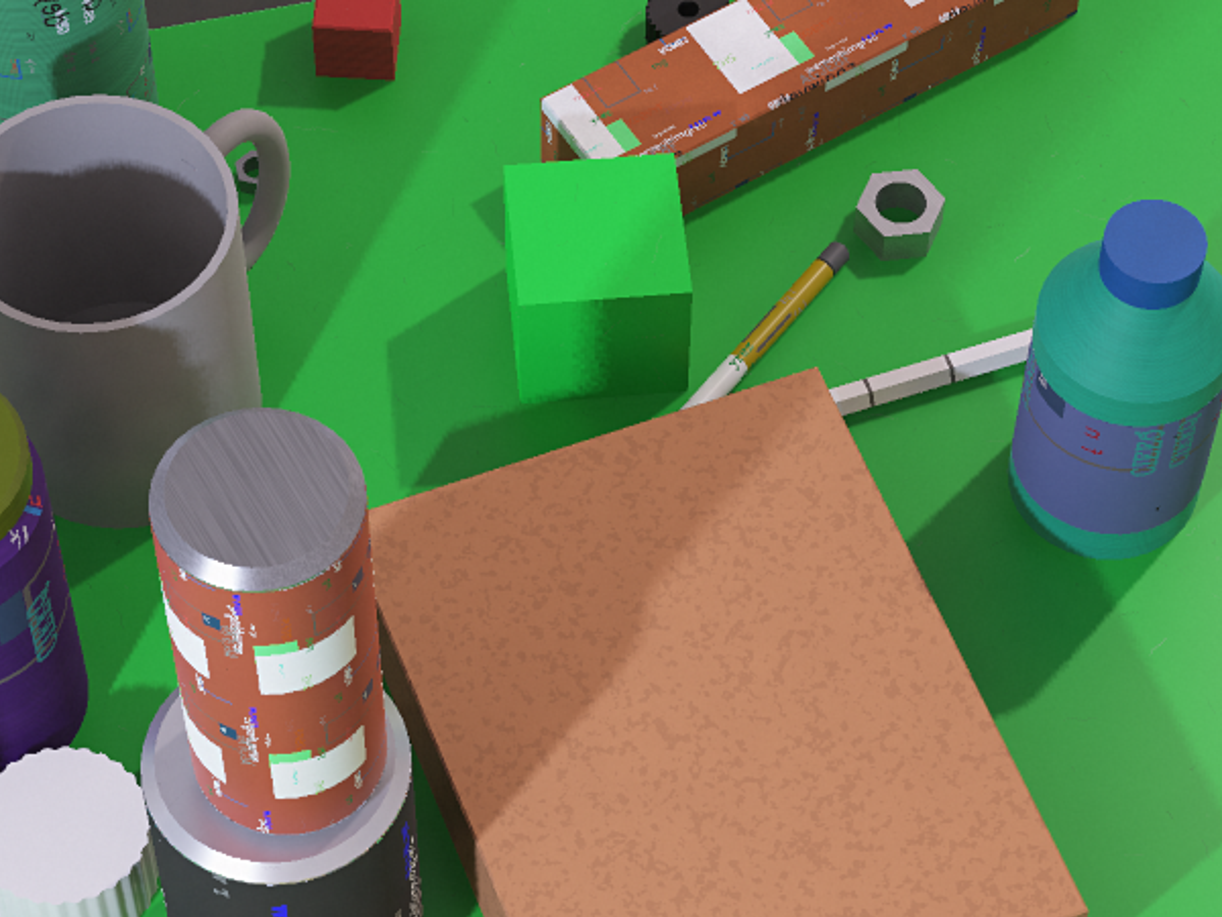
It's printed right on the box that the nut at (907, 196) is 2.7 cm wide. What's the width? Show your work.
Real size ~ 2.7 cm (given)
Answer: 2.7 cm
